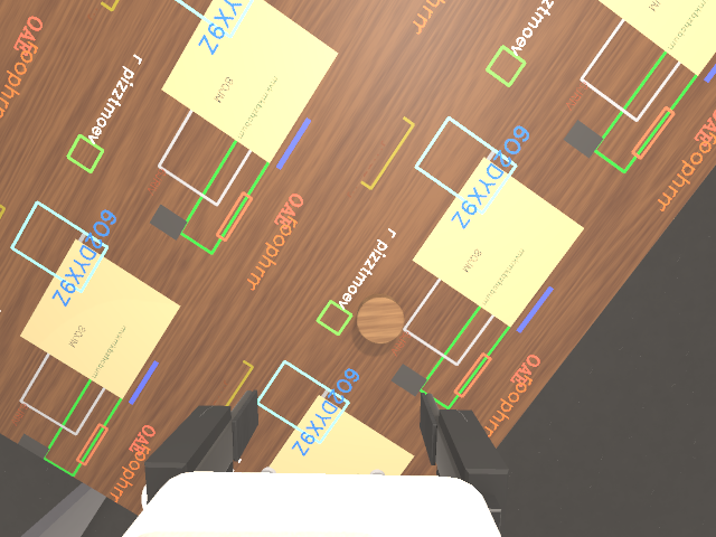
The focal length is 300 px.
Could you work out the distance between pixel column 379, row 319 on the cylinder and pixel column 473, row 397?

A string stretched from pixel column 379, row 319 on the cylinder to pixel column 473, row 397 would measure 17.8 cm.

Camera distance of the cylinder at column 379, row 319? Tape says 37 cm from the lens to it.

Relative to the camera, the cylinder at column 379, row 319 sits at a depth of 37 cm.

